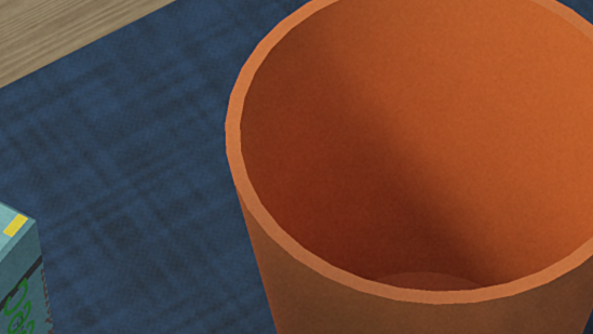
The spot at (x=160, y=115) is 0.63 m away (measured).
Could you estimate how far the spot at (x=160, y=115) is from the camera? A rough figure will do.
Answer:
0.63 m
